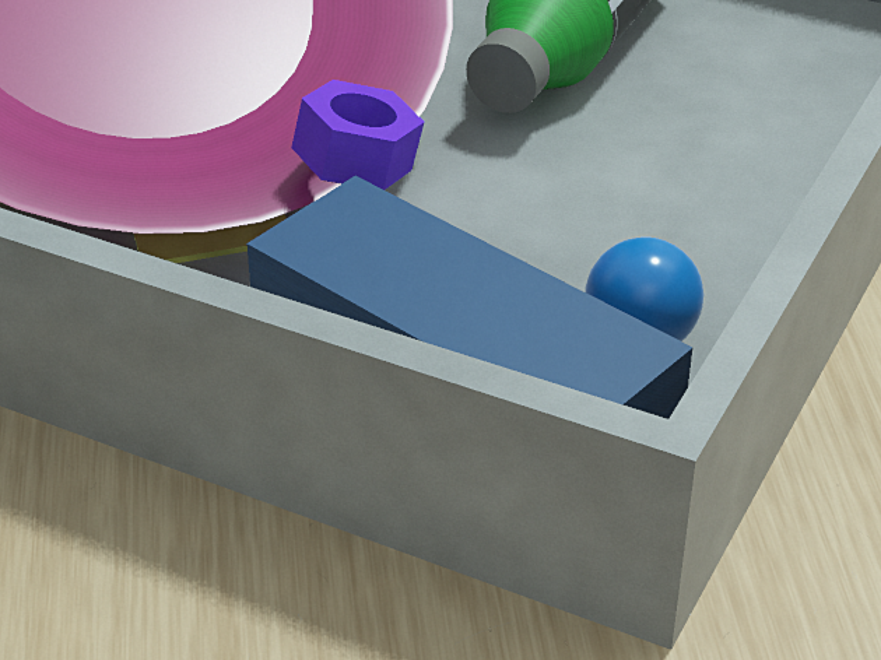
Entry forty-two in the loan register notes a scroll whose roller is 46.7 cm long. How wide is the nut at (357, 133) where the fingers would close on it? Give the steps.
Depth ≈ 66.9 cm
Edge pixels: (297, 123), (417, 147)
Size in the image = √((417 - 297)² + (147 - 123)²) = 122 px
Focal length ≈ 1890 px
Real size = depth · size in the image / focal length = 66.9 · 122 / 1890 = 4.3 cm
